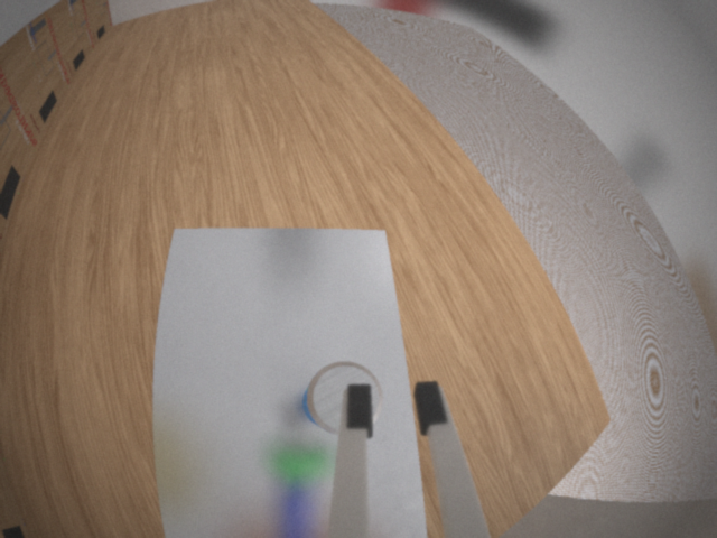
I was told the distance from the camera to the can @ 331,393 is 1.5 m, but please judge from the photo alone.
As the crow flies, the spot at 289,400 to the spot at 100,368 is 0.244 m.
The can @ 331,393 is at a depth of 0.188 m.
